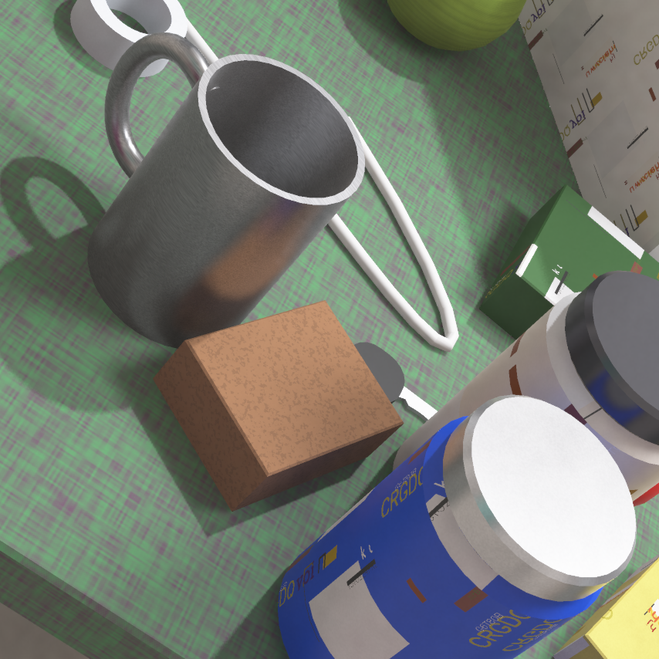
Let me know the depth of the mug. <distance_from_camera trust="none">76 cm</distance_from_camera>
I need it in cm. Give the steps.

True size ≈ 11.2 cm
Edge pixels: (96, 288), (288, 66)
Size in pixels = √((288 - 96)² + (288 - 66)²) = 294 px
Focal length ≈ 1530 px
Distance from the camera = focal length · true size / size in pixels = 1530 · 11.2 / 294 = 58.3 cm
